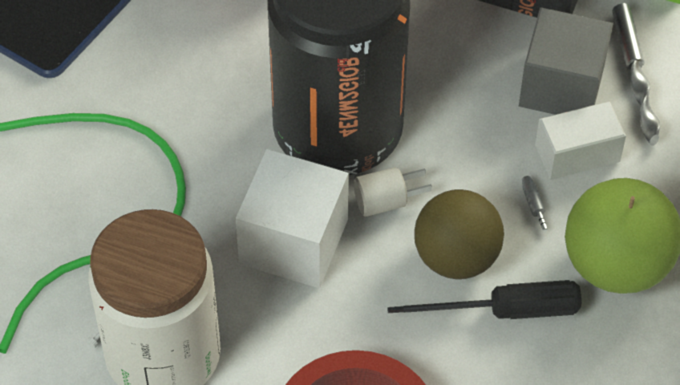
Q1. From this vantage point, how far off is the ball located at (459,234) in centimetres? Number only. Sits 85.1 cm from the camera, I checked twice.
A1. 85.1

